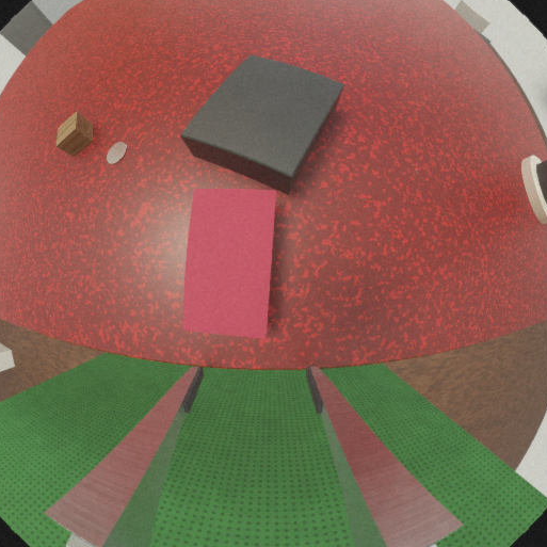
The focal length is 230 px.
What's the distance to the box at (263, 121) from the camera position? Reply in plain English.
The box at (263, 121) sits about 104 mm away.
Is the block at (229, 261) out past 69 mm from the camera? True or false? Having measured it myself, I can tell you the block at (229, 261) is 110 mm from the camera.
true
